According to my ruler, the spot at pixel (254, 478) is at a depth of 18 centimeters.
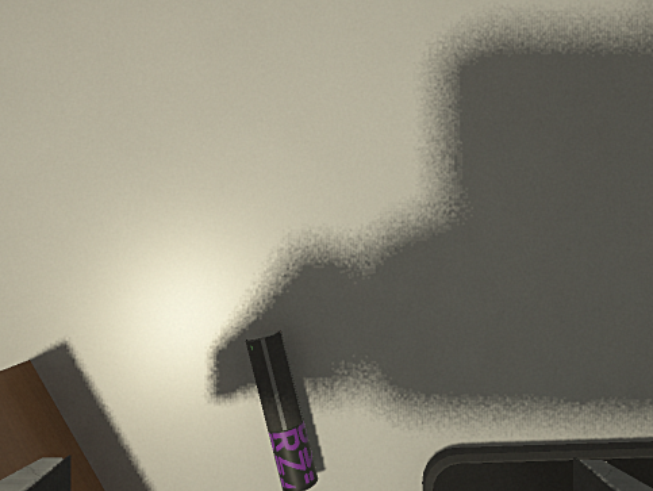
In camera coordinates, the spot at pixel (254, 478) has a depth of 18 centimeters.
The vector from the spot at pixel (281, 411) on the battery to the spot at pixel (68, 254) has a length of 8.6 centimeters.
